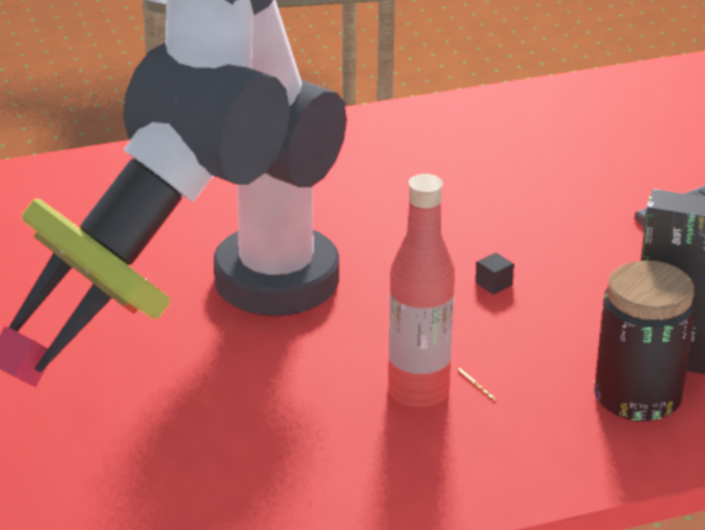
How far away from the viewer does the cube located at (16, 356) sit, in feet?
It's about 5.3ft away.
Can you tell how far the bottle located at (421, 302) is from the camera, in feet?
5.6ft from the camera.
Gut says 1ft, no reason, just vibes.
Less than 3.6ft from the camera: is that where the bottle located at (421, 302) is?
no
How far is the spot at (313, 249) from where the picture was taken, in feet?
I'd estimate 6.3ft.
